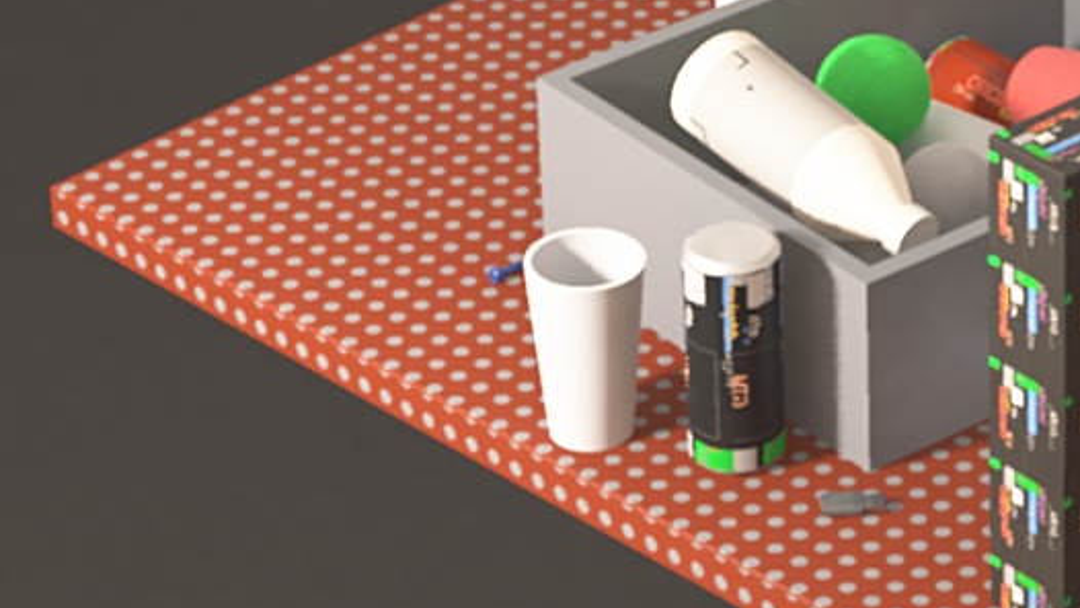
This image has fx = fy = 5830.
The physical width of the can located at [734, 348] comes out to 5cm.
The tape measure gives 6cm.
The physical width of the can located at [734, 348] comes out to 6cm.
